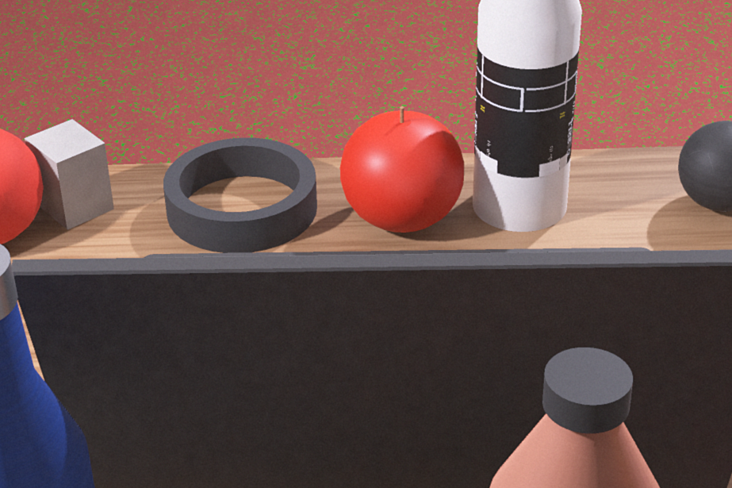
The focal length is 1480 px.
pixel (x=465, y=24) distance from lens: 2.695 m
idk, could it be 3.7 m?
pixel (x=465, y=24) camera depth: 2.695 m
